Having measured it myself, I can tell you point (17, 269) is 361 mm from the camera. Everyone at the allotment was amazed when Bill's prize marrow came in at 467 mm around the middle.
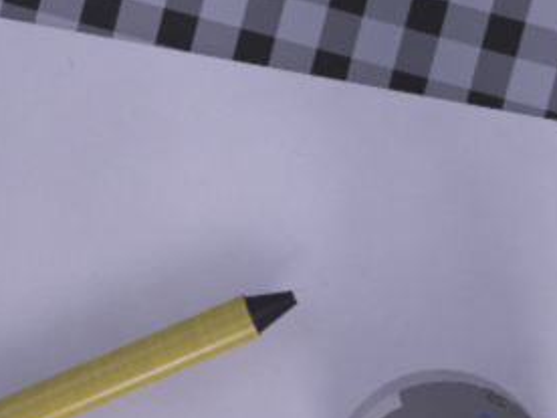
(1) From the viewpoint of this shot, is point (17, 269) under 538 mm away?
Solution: Yes
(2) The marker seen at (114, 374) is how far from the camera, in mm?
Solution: 349 mm
